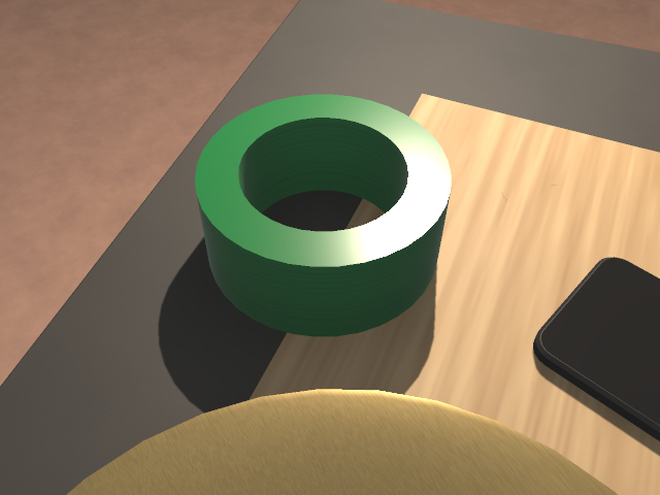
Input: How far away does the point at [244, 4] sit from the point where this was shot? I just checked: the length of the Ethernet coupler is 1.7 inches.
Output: 73.2 inches
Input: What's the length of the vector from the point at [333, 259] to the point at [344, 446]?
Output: 2.8 inches
